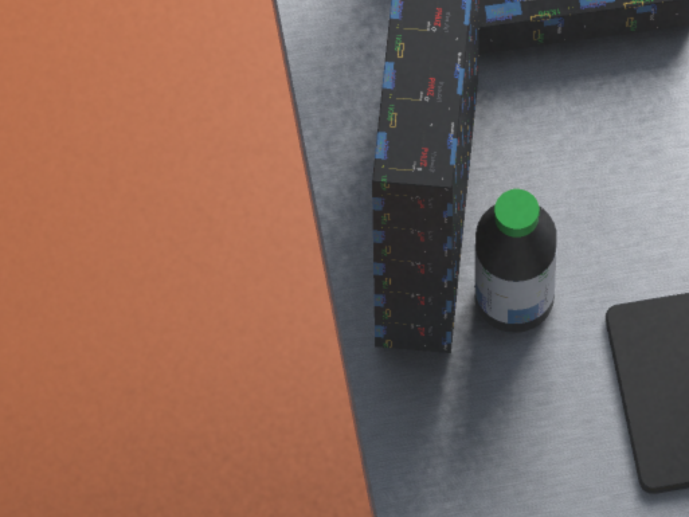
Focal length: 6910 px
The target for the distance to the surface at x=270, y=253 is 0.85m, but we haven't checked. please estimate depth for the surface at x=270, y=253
Maybe 5.52m.
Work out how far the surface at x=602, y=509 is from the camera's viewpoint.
Roughly 4.73m from the viewpoint.
